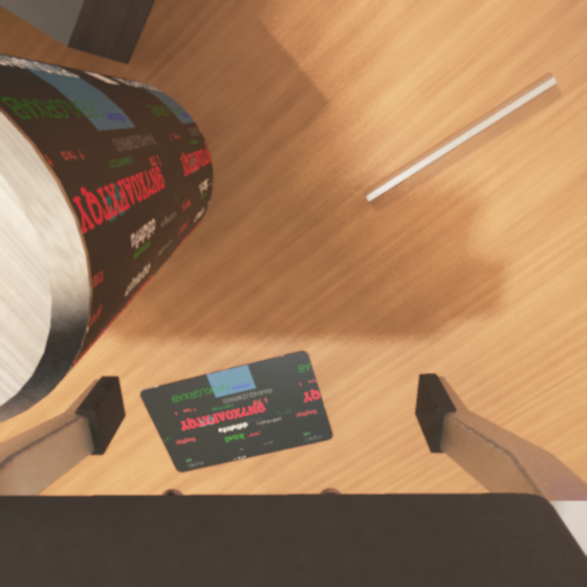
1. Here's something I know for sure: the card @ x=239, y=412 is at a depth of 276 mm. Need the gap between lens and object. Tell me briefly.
The camera is separated from the card @ x=239, y=412 by 276 mm.
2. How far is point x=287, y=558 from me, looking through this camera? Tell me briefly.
Point x=287, y=558 sits 95 mm from the camera.
